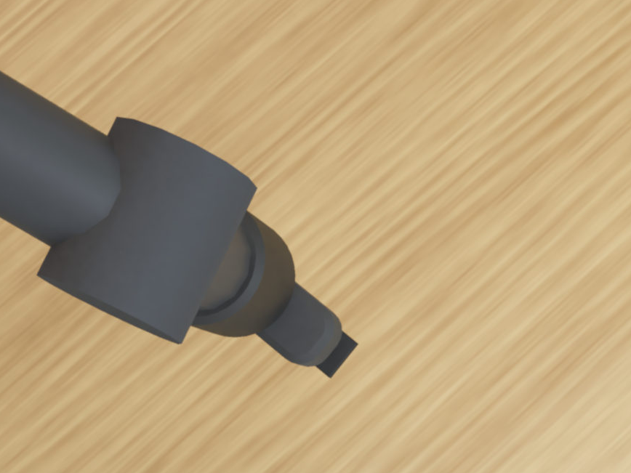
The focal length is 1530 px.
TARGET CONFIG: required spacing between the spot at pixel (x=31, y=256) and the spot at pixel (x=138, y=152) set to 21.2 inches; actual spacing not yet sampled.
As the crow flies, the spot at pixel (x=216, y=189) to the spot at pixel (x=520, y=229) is 16.6 inches.
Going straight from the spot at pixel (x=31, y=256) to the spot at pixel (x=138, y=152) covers 16.1 inches.
